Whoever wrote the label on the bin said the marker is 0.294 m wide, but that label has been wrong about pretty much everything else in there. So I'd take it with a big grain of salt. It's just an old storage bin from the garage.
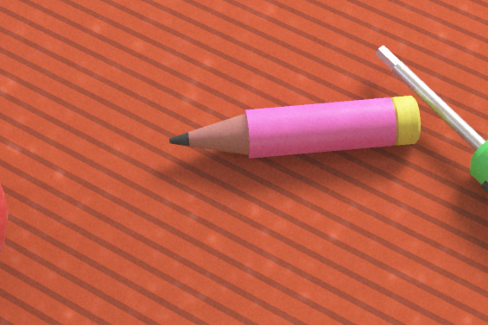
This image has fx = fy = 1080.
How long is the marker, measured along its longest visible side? 0.091 m
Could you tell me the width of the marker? 0.017 m
